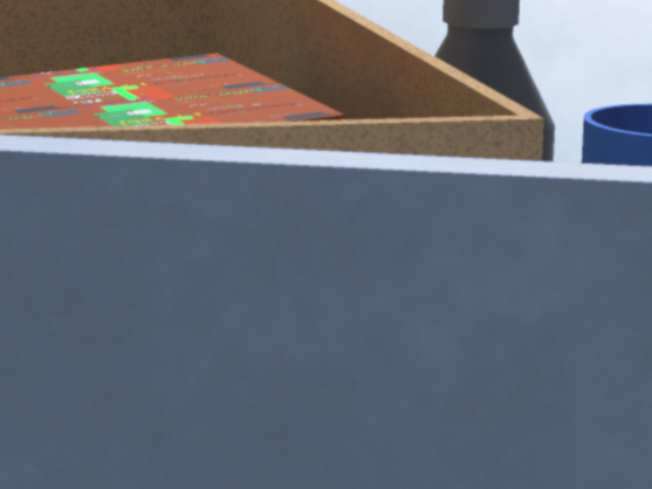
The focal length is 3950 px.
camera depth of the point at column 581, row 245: 106 cm
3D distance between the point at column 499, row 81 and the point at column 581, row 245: 46.9 cm
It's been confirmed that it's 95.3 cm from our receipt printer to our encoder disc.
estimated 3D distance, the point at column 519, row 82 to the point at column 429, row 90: 13.7 cm
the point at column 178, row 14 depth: 167.3 cm
